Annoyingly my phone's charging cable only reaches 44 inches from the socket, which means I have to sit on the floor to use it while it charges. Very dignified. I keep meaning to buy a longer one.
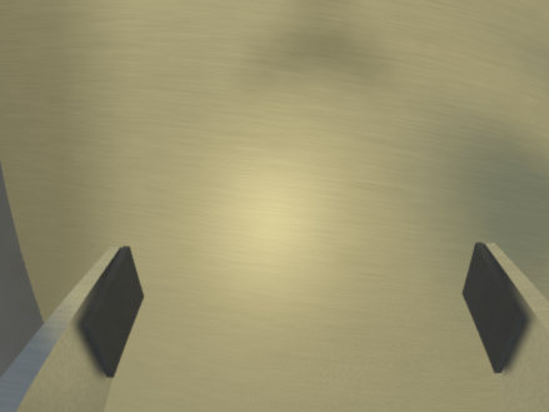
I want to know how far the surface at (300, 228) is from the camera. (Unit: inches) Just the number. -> 9.1
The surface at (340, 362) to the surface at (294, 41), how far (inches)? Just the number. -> 8.2
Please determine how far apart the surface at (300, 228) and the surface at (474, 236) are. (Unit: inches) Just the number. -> 3.8
